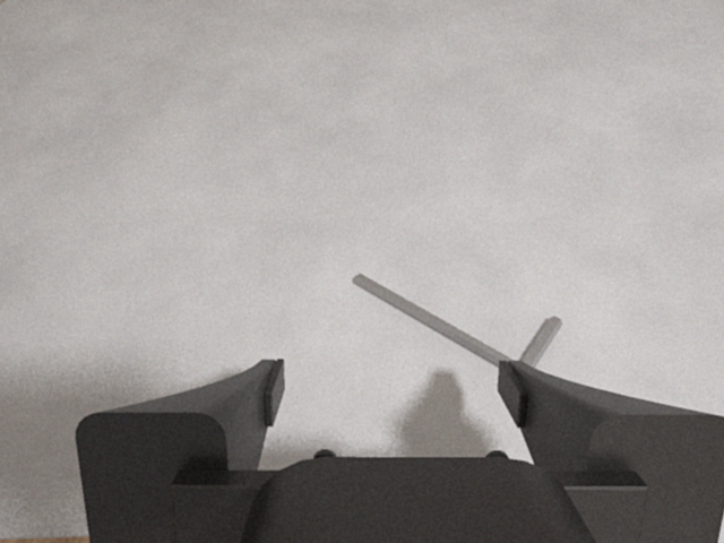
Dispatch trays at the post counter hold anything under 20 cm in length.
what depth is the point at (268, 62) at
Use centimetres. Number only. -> 37.6
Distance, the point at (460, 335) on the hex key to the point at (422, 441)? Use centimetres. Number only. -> 4.7
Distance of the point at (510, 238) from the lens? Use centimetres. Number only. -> 25.5
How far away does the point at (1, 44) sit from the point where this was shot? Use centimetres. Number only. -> 43.3
